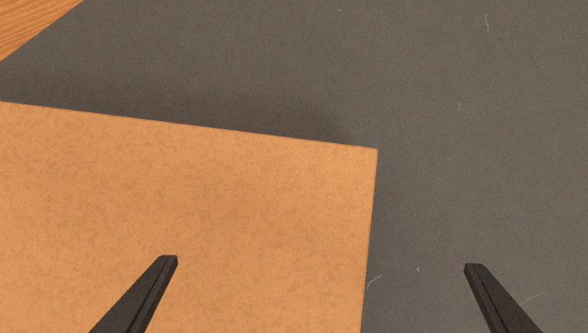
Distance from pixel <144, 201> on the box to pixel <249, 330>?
Approx. 6.5 centimeters
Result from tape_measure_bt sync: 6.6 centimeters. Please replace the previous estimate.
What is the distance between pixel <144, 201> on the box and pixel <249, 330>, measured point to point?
6.6 centimeters
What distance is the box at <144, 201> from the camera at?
Approx. 17.1 centimeters
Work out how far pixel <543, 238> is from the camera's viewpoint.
Approx. 21.2 centimeters
